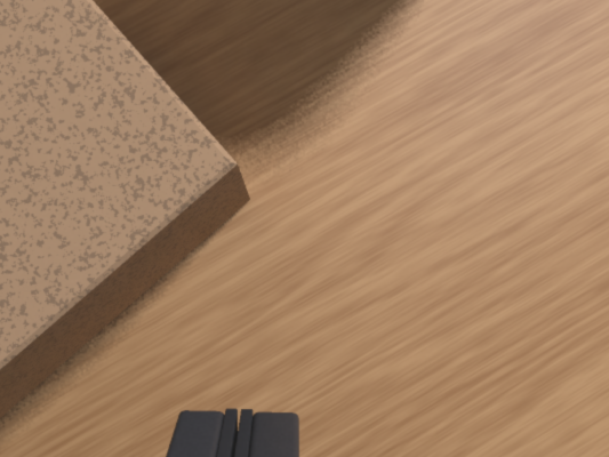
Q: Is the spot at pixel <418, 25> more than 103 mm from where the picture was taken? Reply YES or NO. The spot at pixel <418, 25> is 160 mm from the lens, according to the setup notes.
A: YES
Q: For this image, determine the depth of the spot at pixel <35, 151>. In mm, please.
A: 86 mm
